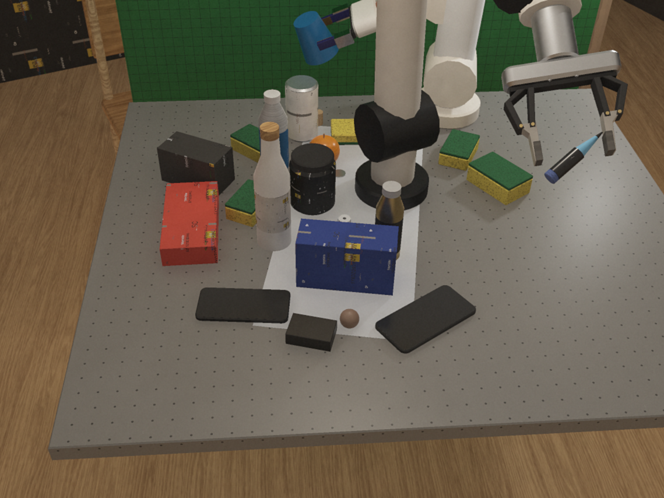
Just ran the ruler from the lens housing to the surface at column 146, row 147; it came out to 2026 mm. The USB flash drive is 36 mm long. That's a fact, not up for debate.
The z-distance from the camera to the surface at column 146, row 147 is 2026 mm.
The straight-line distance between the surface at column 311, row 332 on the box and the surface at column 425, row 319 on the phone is 234 mm.
